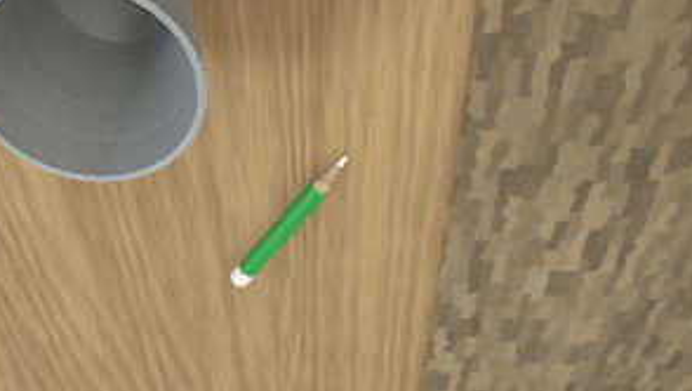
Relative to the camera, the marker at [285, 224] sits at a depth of 16 inches.
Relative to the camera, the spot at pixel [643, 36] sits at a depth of 48.4 inches.
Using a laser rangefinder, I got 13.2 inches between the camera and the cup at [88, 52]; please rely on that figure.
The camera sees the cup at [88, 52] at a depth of 13.2 inches.
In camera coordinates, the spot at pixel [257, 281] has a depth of 18.5 inches.
